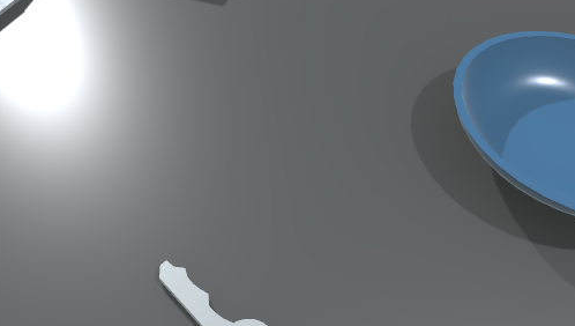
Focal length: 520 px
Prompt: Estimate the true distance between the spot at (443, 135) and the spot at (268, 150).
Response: Around 66mm

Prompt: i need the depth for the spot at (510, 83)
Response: Around 208mm

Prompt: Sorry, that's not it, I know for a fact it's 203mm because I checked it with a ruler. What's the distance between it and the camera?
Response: 203mm

